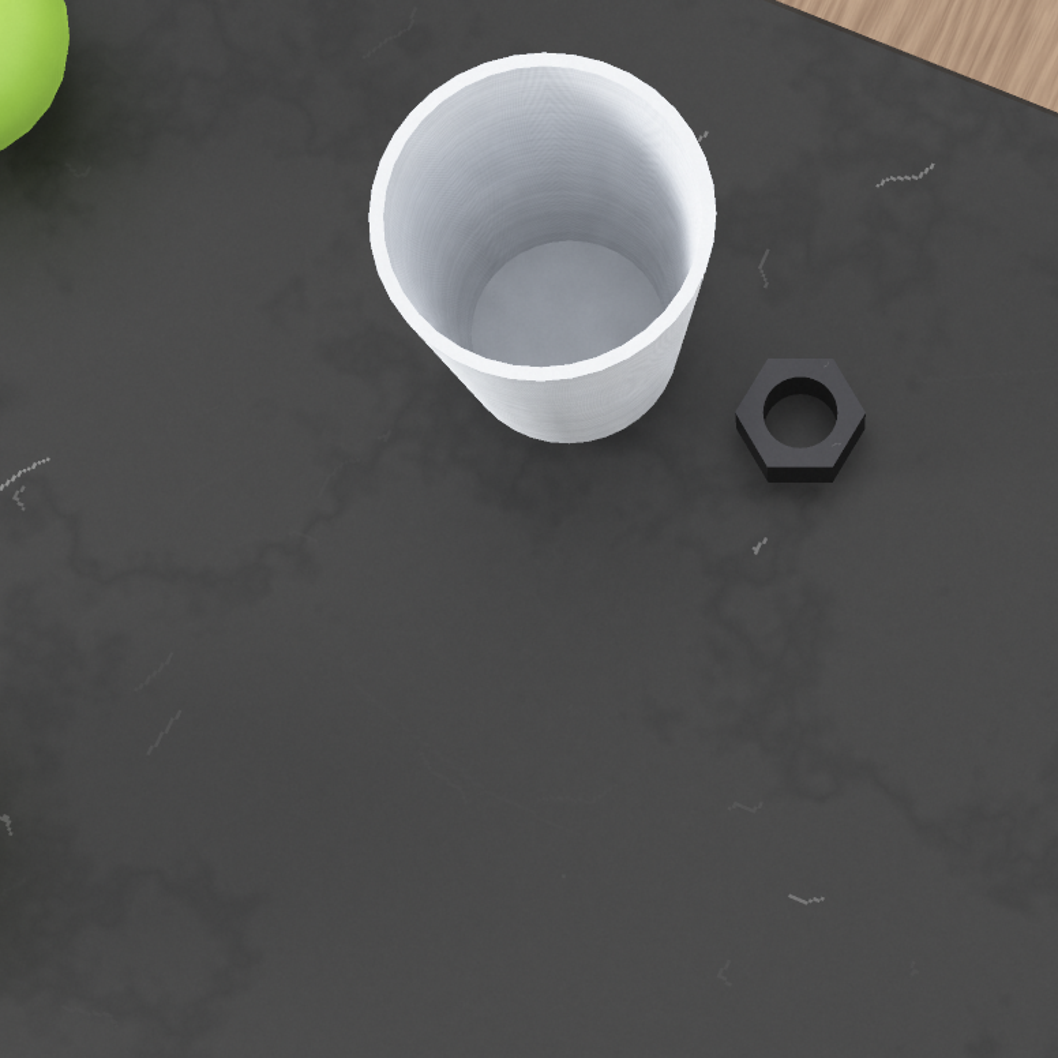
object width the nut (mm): 29
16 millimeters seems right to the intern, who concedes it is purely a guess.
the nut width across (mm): 29
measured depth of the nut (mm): 814
